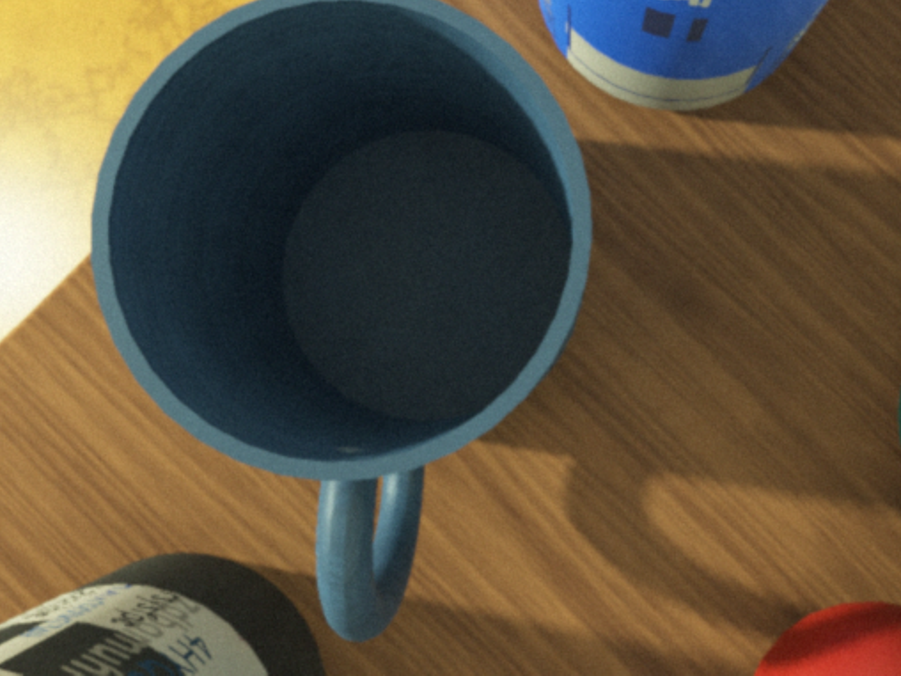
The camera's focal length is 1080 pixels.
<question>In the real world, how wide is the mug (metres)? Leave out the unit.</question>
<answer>0.081</answer>
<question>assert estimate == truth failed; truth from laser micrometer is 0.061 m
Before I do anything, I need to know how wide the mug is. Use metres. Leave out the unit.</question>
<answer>0.061</answer>
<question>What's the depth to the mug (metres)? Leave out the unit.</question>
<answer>0.216</answer>
